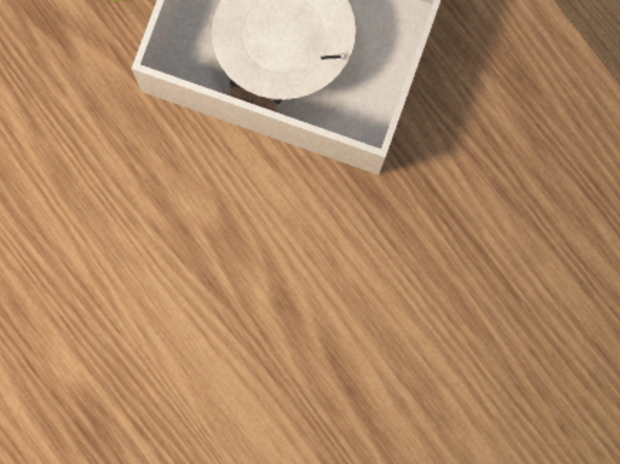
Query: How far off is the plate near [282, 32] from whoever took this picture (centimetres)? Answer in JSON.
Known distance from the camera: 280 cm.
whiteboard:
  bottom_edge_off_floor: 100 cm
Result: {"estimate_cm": 280}
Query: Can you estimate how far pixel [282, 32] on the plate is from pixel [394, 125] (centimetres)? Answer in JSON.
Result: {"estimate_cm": 28}
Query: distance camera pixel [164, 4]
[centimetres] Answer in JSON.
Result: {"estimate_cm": 274}
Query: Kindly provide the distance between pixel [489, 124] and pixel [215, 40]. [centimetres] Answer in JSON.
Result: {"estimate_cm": 52}
